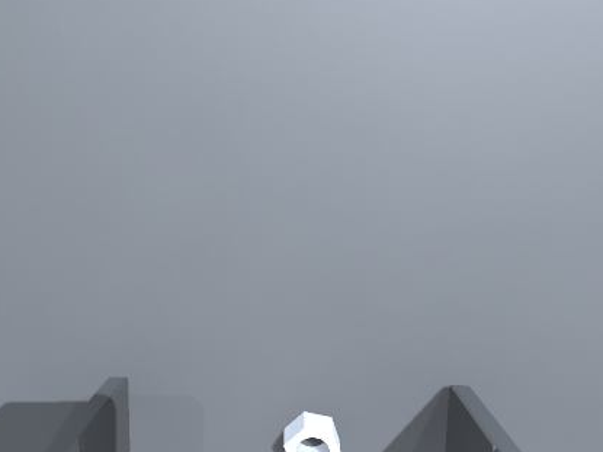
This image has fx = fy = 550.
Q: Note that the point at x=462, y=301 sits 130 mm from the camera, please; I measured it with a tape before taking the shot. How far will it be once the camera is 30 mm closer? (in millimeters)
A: 100 mm
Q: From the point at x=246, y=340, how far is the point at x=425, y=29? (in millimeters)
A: Approximately 80 mm
